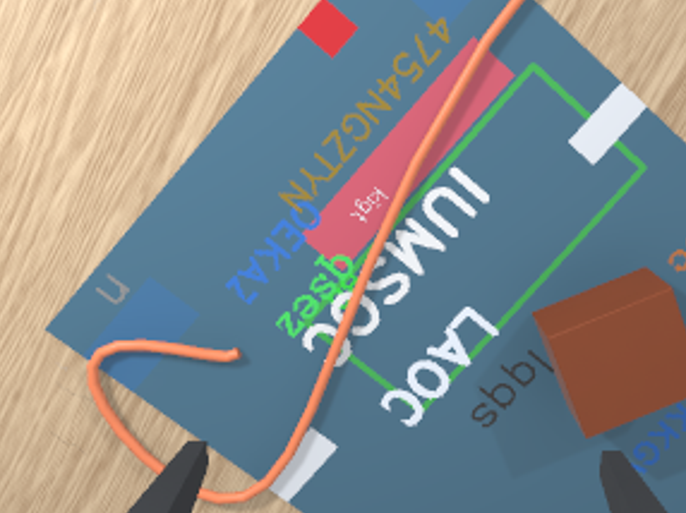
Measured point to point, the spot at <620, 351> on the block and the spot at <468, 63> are 15.2 cm apart.
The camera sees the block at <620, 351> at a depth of 32.8 cm.
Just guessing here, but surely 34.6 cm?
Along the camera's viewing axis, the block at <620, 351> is 32.8 cm out.
